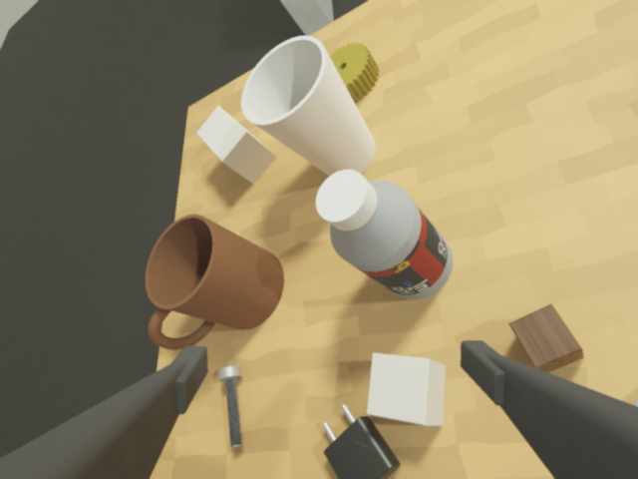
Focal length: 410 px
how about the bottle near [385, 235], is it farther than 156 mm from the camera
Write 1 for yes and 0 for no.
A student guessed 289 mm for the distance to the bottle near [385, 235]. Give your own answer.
1.
